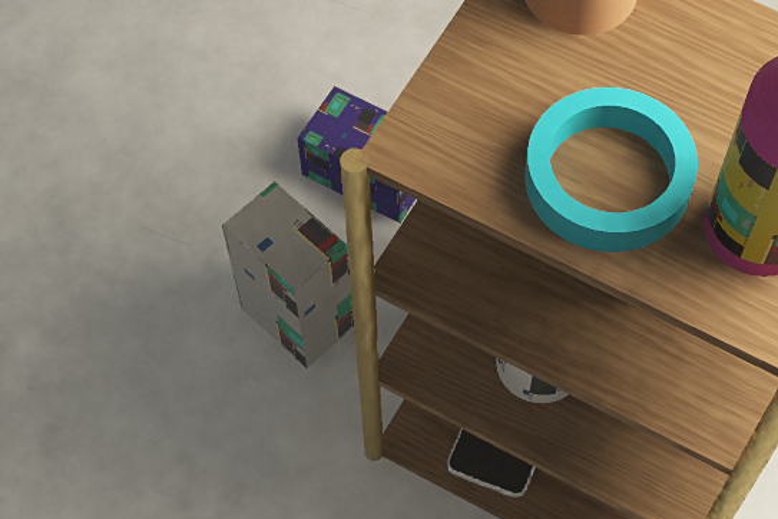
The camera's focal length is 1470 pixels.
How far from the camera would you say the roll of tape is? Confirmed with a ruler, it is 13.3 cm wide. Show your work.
True span = 13.3 cm, as given
Endpoints: (528, 142), (689, 196)
Span in pixels = √((689 − 528)² + (196 − 142)²) = 170 px
Depth = focal length × true span / span in pixels = 1470 × 13.3 / 170 = 115.0 cm
